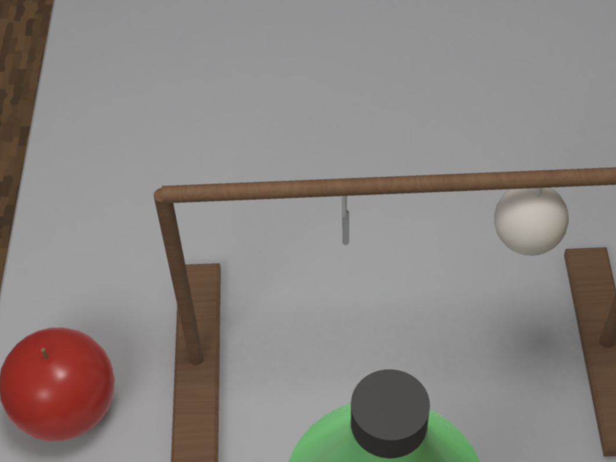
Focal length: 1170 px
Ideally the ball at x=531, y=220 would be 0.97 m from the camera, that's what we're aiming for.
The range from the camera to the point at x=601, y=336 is 0.79 m.
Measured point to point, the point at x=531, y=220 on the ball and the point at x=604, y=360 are 0.18 m apart.
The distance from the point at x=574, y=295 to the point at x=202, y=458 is 0.29 m.
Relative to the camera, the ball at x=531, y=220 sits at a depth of 0.66 m.
